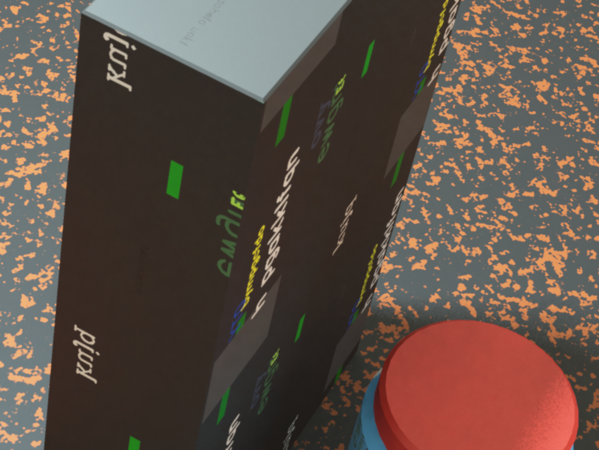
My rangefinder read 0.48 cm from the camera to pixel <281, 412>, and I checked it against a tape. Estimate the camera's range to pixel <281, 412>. I think there's been a mix-up: it looks like 68.4 cm, not 0.48 cm.
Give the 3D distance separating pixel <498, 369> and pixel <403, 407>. 4.2 cm
